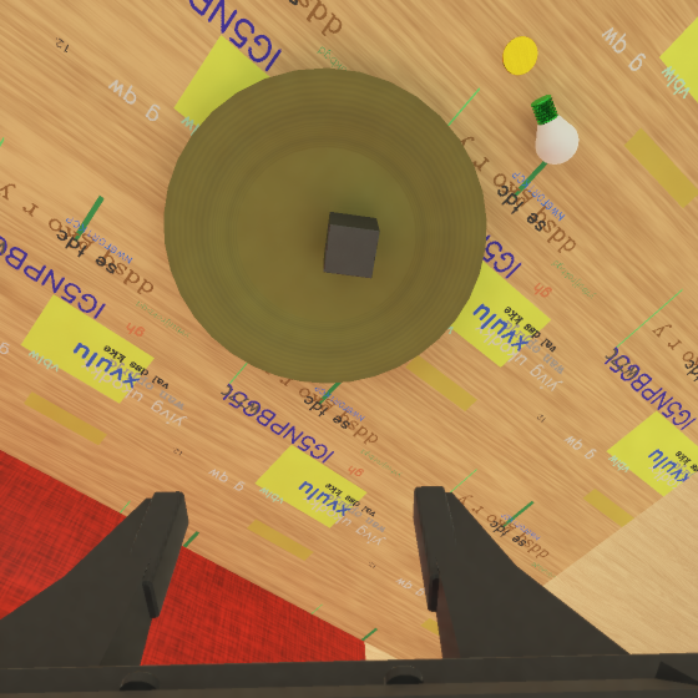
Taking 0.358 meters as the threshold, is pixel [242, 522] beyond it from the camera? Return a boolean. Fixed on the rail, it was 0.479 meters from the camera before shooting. true
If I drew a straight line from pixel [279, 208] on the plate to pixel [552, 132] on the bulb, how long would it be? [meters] Straight line: 0.162 meters.
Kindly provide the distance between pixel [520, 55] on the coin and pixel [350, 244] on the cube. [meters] Straight line: 0.139 meters.
